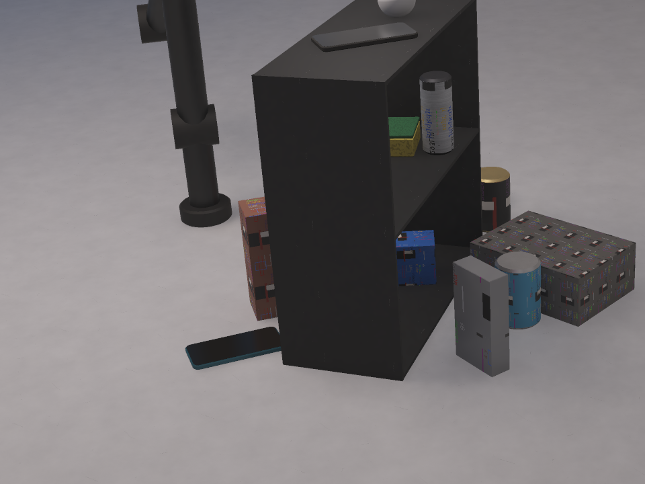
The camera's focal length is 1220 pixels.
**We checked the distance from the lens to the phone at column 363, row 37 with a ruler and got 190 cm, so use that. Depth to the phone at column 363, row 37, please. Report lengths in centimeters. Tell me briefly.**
It's 190 centimeters.

